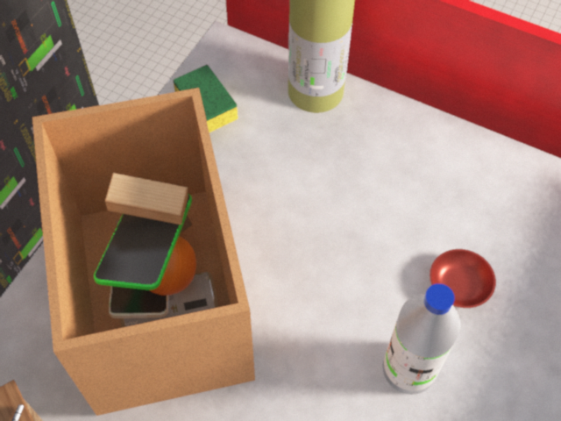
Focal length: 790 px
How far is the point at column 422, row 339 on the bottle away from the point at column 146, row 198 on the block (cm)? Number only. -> 35.4
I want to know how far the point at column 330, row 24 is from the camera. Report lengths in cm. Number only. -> 105.1
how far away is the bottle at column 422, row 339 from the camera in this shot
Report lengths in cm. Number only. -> 85.1
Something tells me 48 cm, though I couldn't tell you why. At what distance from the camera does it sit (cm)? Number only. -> 85.1
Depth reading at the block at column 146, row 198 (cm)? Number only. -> 92.4
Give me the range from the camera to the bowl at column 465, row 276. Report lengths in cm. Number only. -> 106.7
